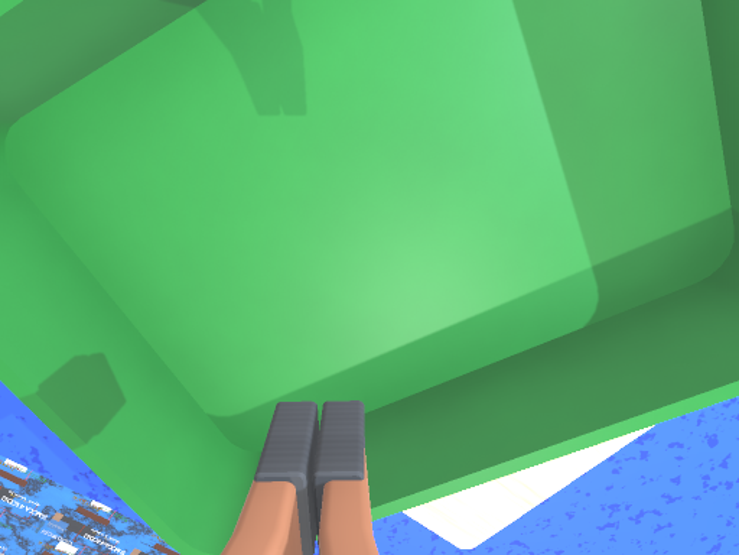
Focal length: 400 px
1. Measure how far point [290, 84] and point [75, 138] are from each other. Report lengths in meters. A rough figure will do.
0.1
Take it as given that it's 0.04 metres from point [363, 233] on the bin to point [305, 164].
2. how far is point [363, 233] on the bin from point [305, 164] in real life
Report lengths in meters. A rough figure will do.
0.04
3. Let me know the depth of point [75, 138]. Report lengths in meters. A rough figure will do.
0.17
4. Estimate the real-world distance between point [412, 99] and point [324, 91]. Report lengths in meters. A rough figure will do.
0.04
